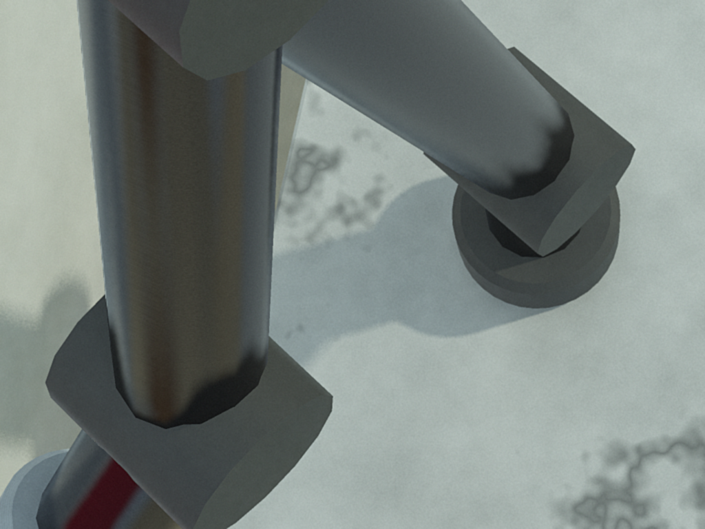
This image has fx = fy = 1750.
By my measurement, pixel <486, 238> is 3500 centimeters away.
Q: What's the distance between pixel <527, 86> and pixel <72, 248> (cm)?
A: 33.5 centimeters
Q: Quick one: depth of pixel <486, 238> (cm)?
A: Roughly 76.1 centimeters. The 3500 centimeters figure must have the wrong number or unit.
